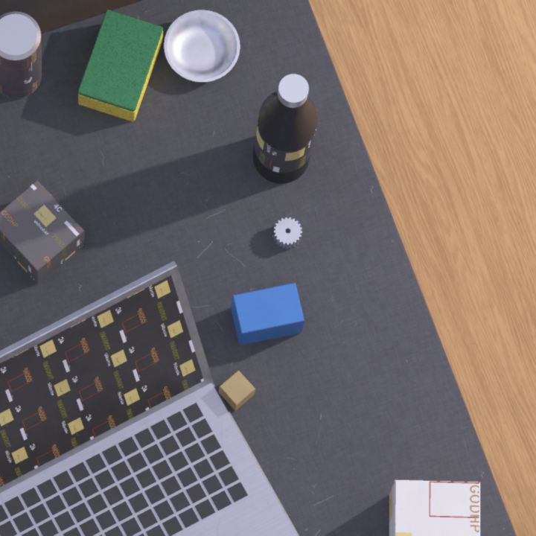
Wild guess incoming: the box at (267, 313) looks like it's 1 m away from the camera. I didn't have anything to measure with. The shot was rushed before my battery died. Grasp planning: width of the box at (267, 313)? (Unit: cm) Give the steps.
Distance from the camera ≈ 385.1 cm
Endpoints: (234, 320), (300, 307)
Span in pixels = √((300 − 234)² + (320 − 307)²) = 67 px
Focal length ≈ 3740 px
True span = distance from the camera × span in pixels ÷ focal length = 385.1 × 67 ÷ 3740 = 6.9 cm
